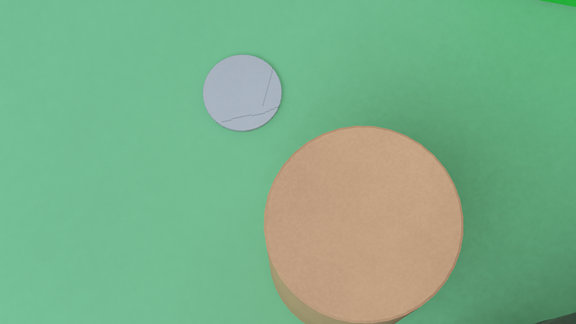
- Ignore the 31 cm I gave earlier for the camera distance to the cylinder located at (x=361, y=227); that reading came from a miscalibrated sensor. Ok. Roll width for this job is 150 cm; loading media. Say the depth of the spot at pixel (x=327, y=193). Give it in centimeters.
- 27 cm
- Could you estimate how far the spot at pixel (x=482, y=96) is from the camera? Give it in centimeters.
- 35 cm
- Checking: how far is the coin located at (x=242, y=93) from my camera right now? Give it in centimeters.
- 35 cm
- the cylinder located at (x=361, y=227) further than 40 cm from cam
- No
